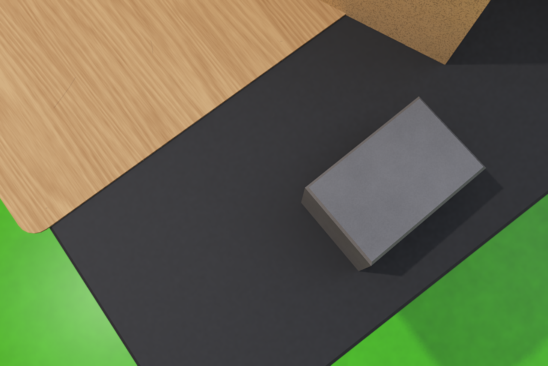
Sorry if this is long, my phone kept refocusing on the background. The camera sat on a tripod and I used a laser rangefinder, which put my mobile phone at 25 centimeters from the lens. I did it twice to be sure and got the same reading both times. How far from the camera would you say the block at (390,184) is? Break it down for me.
True size ≈ 8.4 cm
Edge pixels: (328, 234), (451, 131)
Size in the image = √((451 − 328)² + (234 − 131)²) = 160 px
Focal length ≈ 520 px
Depth = focal length × true size / size in the image = 520 × 8.4 / 160 = 27.3 cm
